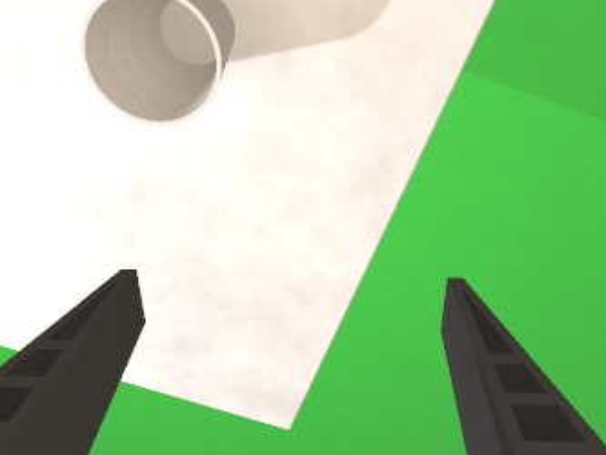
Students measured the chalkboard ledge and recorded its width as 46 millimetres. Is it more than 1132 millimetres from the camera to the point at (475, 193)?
yes

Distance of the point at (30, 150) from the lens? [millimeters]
431 millimetres

